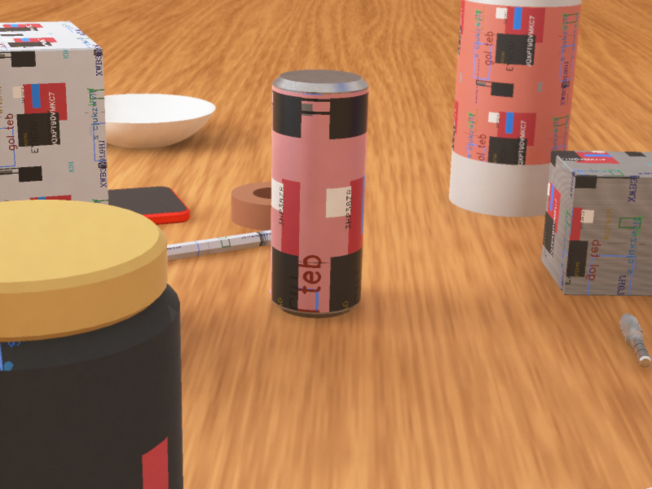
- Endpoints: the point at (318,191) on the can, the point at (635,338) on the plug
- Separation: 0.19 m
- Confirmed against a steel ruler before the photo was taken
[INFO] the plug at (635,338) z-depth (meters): 0.6
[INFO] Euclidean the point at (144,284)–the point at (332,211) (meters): 0.338
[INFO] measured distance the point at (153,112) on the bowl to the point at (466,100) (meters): 0.38
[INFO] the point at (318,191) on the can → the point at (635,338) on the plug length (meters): 0.19
